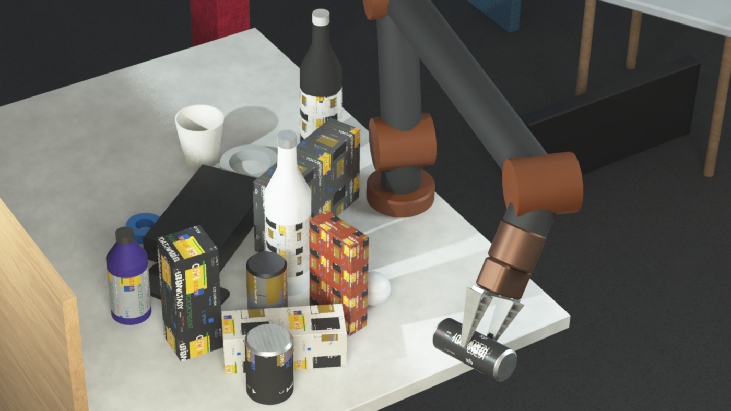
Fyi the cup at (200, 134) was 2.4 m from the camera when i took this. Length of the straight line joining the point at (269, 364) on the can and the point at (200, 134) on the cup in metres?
0.48 m
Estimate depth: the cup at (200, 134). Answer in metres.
2.4 m
